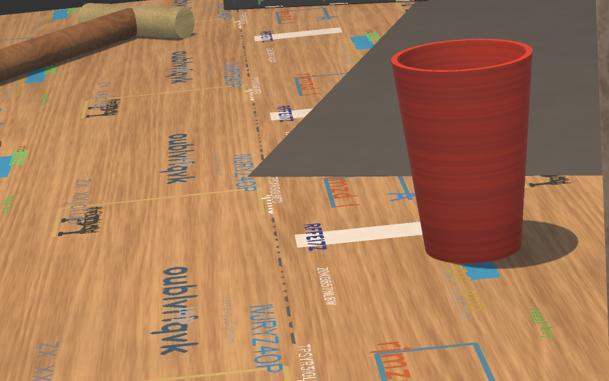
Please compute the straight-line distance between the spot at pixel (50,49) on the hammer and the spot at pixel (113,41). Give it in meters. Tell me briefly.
Estimated: 0.082 m.
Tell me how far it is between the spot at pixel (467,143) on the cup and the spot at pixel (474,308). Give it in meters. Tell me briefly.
Straight line: 0.082 m.
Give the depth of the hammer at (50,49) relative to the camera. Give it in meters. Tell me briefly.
Roughly 1.297 m from the viewpoint.
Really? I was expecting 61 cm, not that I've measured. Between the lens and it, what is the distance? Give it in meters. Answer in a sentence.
The hammer at (50,49) sits about 1.297 m away.
